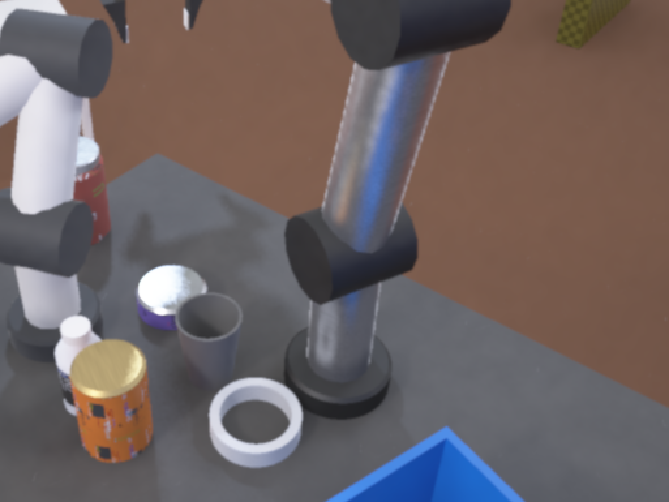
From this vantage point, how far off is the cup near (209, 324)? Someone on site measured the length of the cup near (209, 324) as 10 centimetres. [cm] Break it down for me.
Physical size = 10.0 cm, as given
Opposite edges: (196, 387), (212, 293)
Apparent size = sqrt((212 - 196)^2 + (387 - 293)^2) = 95 px
Focal length: about 830 px
Depth = focal length * physical size / apparent size = 830 * 10.0 / 95 = 87.4 cm
